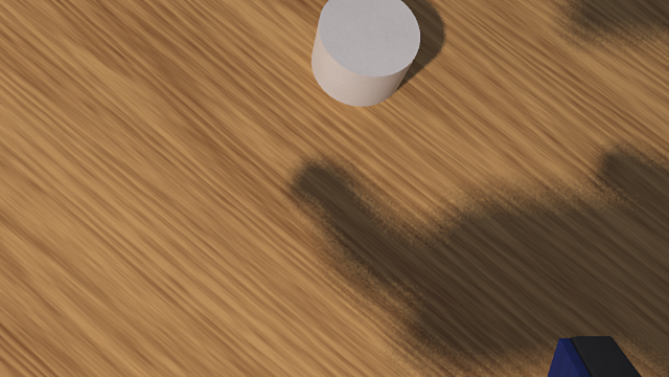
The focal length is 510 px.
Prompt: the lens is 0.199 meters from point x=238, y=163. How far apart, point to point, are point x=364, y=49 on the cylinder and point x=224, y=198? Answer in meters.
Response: 0.078

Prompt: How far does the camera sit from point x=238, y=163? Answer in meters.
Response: 0.199

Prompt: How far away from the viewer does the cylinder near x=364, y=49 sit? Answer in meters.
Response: 0.194

